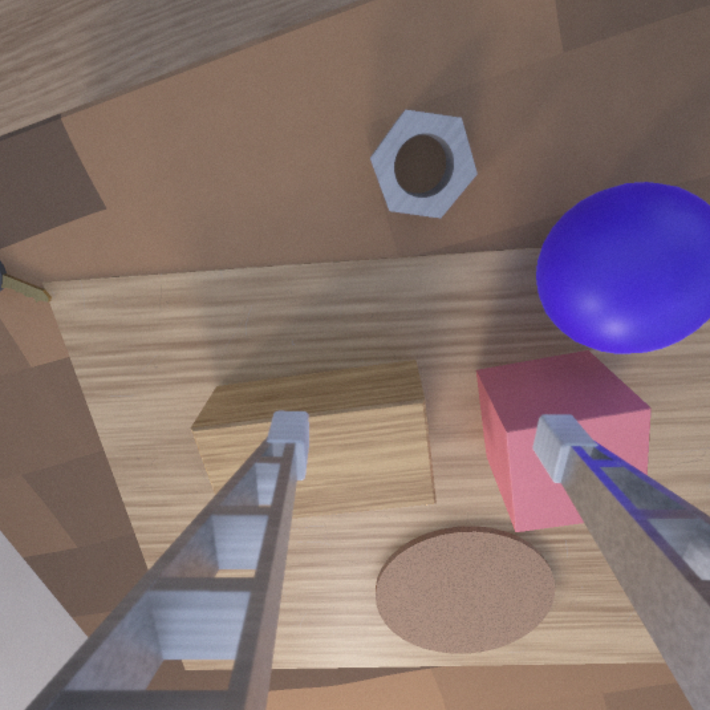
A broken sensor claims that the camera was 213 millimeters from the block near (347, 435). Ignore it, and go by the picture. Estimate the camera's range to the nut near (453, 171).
154 millimeters
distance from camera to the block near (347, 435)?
177 millimeters
